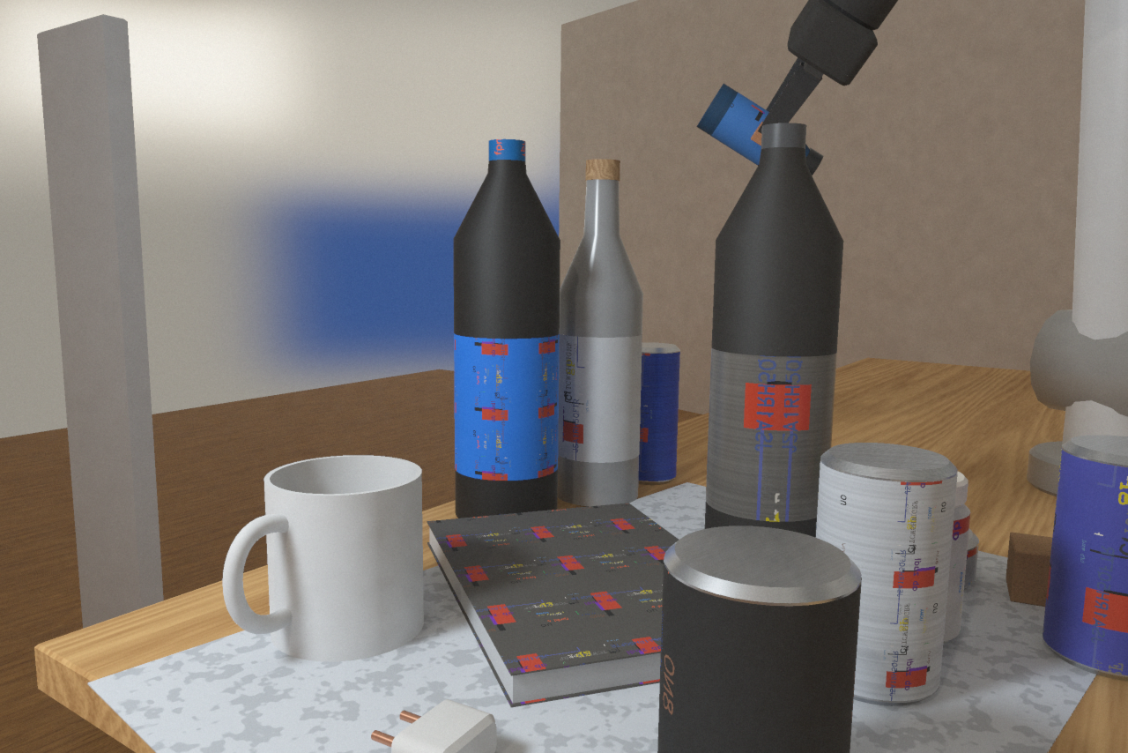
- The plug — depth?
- Somewhere near 0.361 m.
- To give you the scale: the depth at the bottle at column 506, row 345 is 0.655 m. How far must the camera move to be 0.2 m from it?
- Going by the figure you gave, it's 0.455 m.
